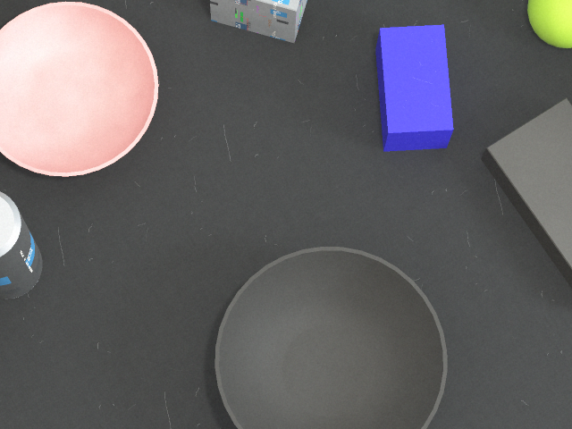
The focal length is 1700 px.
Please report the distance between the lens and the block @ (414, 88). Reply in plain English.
4.3 ft or so.

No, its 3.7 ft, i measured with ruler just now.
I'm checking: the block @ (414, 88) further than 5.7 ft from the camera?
No.

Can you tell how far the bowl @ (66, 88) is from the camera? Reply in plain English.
3.8 ft from the camera.

